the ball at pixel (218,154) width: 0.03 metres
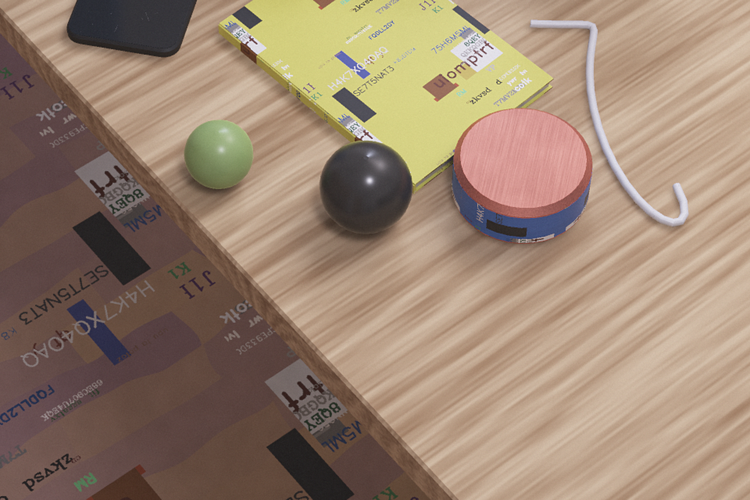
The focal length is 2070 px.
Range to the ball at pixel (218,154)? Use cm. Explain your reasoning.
True span ≈ 3.0 cm (your figure)
Edges: (184, 154), (252, 154)
Span in the image = 252 - 184 = 68 px
Depth = focal length · true span / span in the image = 2070 · 3.0 / 68 = 91.3 cm
